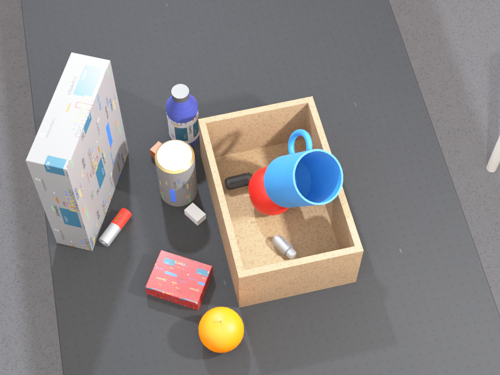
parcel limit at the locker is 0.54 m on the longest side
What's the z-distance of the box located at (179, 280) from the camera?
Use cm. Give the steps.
Actual span ≈ 9.5 cm
Edge pixels: (152, 271), (206, 288)
Span in pixels = √((206 - 152)² + (288 - 271)²) = 57 px
Focal length ≈ 970 px
Distance from the camera = focal length × actual span / span in pixels = 970 × 9.5 / 57 = 161.7 cm
